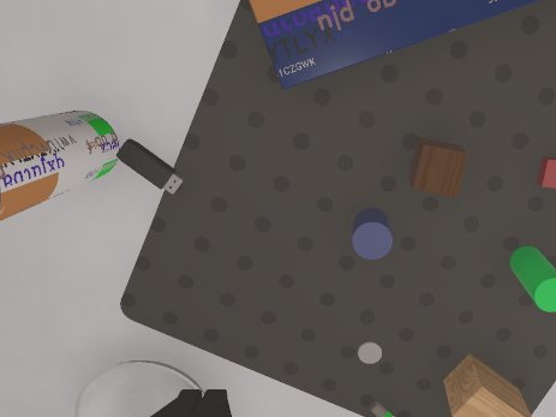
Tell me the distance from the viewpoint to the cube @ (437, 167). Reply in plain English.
Relative to the camera, the cube @ (437, 167) sits at a depth of 12.8 in.

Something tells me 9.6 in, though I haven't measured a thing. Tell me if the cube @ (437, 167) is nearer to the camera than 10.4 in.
No

